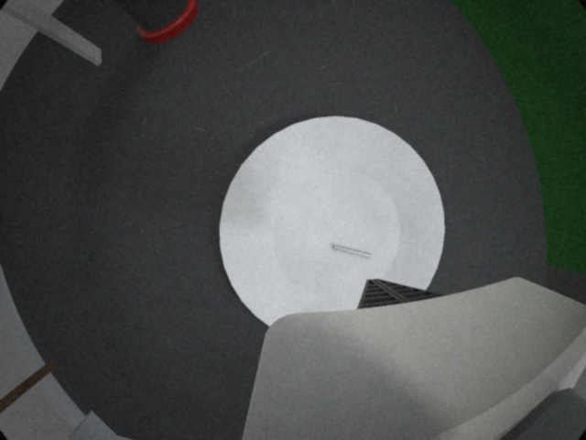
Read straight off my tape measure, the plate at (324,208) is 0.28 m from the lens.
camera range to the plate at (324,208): 0.28 m
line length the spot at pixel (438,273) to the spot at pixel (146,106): 0.53 m
